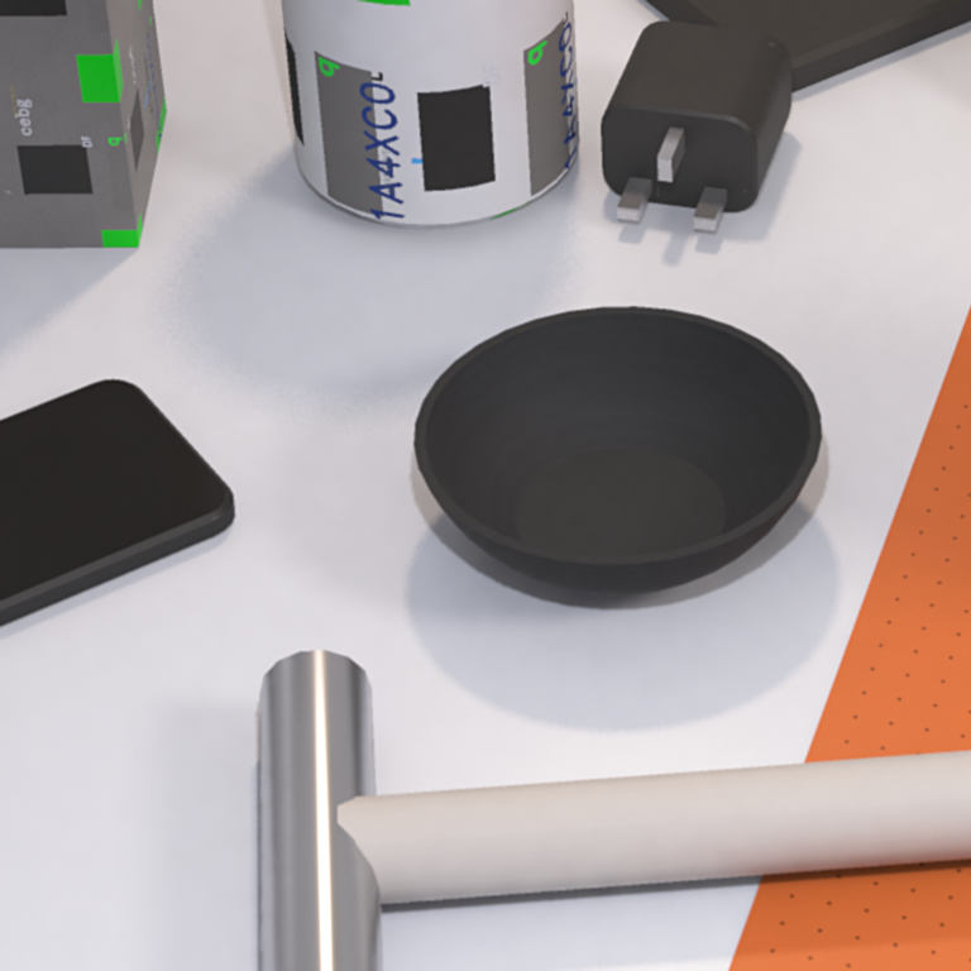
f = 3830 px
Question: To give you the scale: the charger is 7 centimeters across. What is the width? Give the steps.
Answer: Real size = 7.0 cm, as given
No estimate is needed, so the answer is 7.0 cm.
